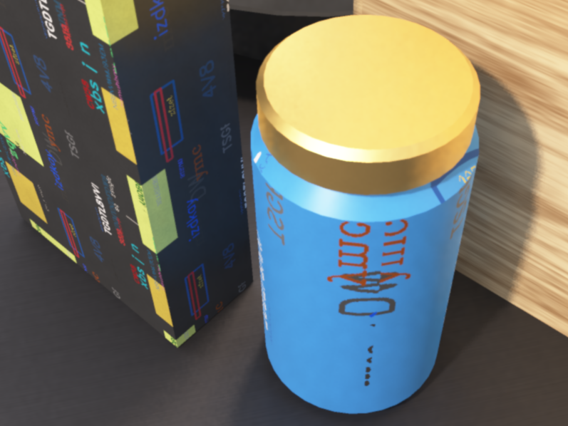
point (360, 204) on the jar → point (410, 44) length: 0.045 m
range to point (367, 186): 0.197 m
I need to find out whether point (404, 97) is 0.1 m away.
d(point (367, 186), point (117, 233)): 0.106 m
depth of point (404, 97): 0.202 m
